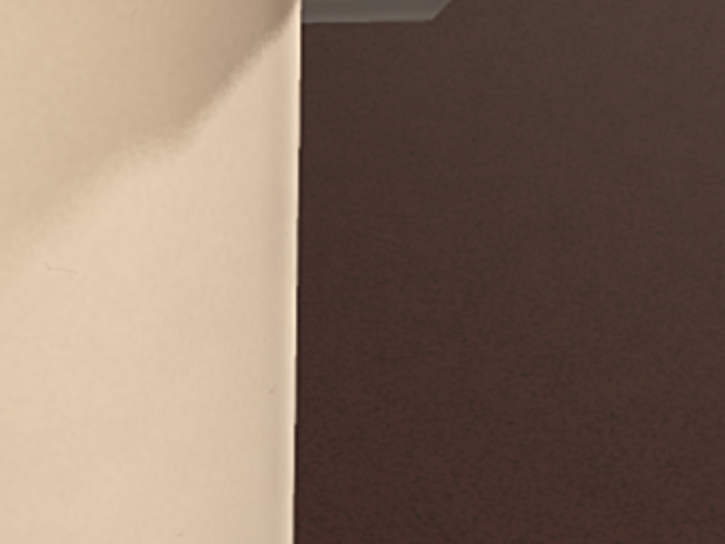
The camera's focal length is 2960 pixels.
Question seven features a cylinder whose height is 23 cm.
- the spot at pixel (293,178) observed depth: 27.5 cm
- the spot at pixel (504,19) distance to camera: 456.5 cm
